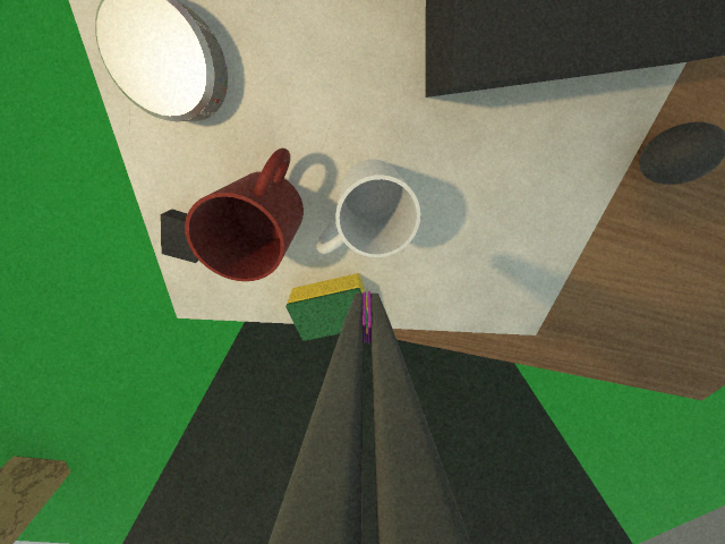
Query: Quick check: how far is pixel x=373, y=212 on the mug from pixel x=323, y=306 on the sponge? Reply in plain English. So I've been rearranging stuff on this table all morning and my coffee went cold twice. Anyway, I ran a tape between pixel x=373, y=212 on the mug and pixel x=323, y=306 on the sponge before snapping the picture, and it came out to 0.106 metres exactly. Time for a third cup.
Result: It comes to 0.106 metres.
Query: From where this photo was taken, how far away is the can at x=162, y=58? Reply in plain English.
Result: That's 0.17 metres.
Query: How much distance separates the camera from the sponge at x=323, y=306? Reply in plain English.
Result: 0.267 metres from the camera.
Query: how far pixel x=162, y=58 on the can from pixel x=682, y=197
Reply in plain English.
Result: I get 0.454 metres.
